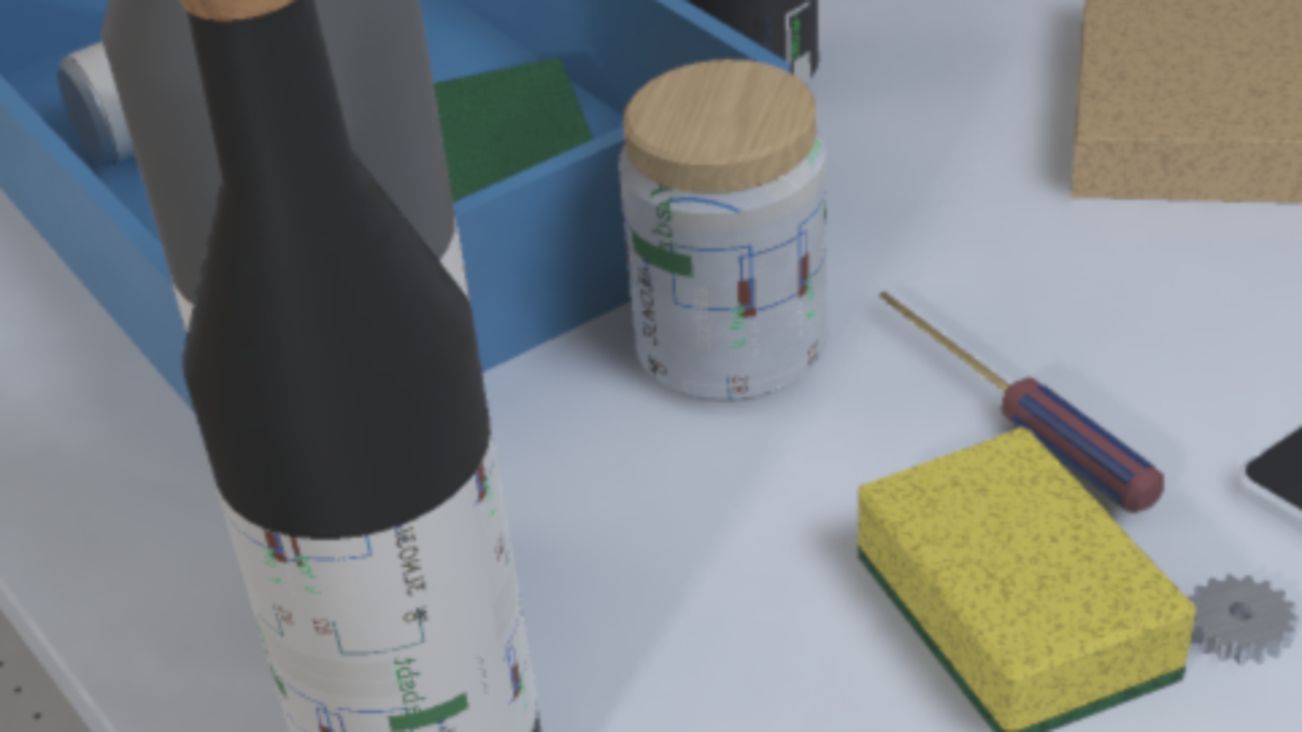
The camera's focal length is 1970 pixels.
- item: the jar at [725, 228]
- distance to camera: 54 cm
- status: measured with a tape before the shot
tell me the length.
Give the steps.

Distance ≈ 54.0 cm (given)
Endpoints: (722, 60), (722, 398)
Size in pixels = 398 − 60 = 338 px
True size = distance × size in pixels ÷ focal length = 54.0 × 338 ÷ 1970 = 9.3 cm
